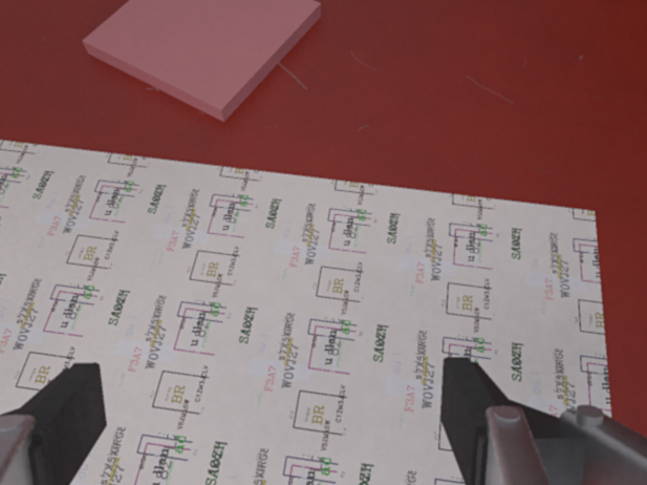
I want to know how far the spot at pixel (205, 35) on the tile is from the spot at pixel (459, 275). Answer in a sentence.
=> Between the spot at pixel (205, 35) on the tile and the spot at pixel (459, 275), the distance is 190 mm.
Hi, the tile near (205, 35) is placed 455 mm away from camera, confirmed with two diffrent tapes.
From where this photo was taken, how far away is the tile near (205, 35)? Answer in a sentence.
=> The tile near (205, 35) is at a depth of 455 mm.
